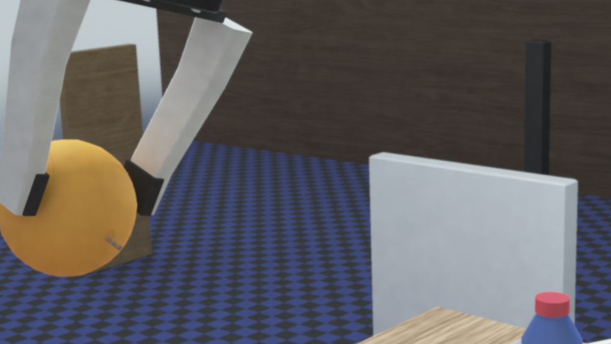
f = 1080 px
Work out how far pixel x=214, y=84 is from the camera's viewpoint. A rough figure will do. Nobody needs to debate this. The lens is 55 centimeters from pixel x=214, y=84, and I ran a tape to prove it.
55 centimeters
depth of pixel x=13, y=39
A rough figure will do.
47 centimeters
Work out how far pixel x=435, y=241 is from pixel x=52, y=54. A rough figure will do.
167 centimeters
